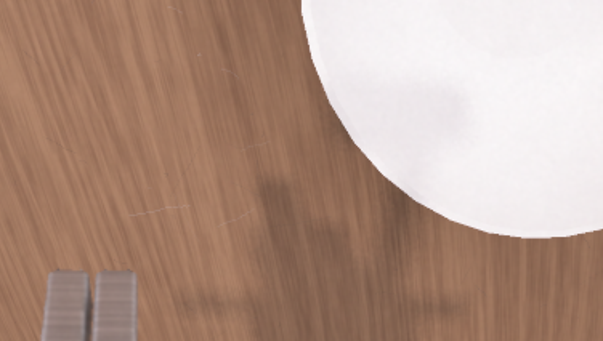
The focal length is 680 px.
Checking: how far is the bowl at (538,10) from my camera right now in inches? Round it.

Approx. 11 in.

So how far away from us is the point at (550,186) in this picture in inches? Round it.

Approx. 11 in.

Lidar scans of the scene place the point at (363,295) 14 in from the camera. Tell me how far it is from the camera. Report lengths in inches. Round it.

14 in.

